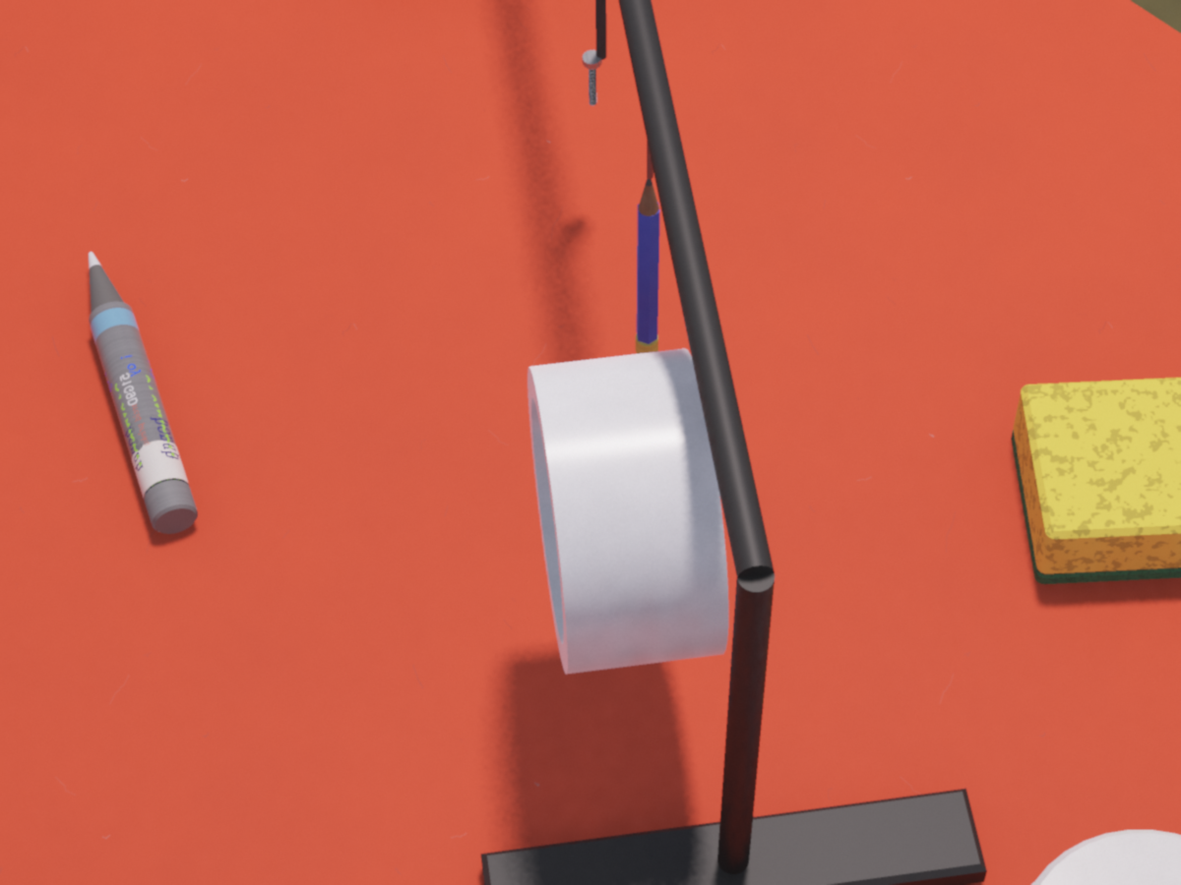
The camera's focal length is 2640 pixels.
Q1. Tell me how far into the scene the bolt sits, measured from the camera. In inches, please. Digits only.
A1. 37.6

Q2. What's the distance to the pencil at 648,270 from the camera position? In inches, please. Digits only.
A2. 34.6

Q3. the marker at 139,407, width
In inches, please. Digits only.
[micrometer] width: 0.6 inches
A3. 0.6

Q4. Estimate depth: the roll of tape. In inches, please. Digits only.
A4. 28.2

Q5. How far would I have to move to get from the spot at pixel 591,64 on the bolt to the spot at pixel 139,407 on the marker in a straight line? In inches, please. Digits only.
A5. 7.6

